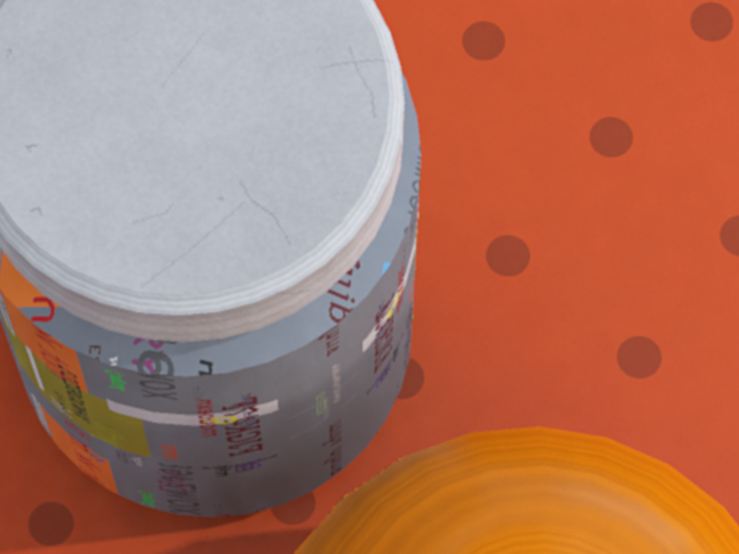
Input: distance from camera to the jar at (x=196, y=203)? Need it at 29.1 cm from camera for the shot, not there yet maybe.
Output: 37.6 cm or so.
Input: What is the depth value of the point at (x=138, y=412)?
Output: 40.8 cm from the camera.
